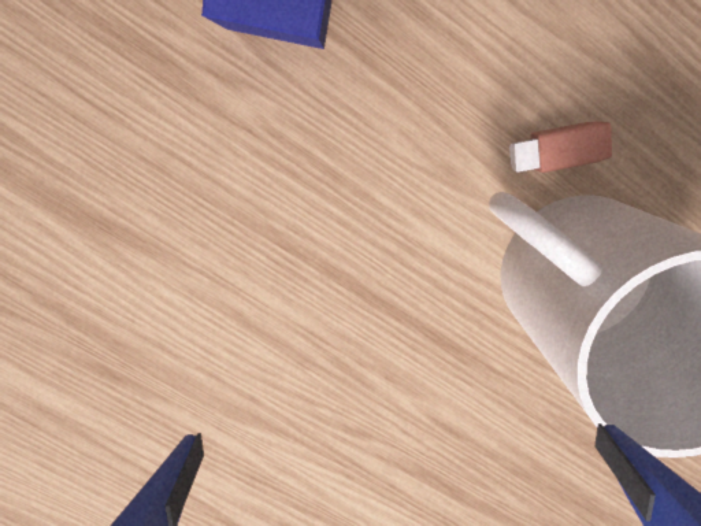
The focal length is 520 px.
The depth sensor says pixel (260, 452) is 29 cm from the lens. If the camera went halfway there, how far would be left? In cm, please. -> 14.5 cm
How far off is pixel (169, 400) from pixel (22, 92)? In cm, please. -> approx. 16.6 cm
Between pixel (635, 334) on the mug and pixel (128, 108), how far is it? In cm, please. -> approx. 25.9 cm
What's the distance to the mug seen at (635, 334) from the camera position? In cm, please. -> approx. 24.6 cm
